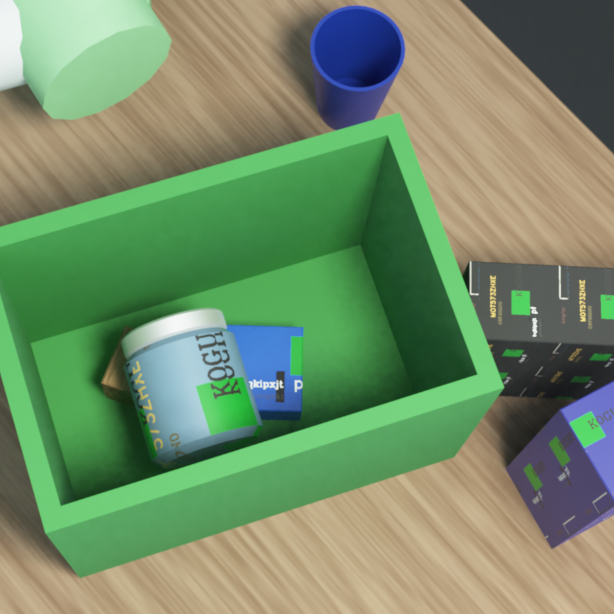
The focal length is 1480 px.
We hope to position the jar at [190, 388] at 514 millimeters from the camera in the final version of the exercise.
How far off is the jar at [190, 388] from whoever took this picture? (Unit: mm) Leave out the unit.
1026

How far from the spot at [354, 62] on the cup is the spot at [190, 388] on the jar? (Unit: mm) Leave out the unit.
343

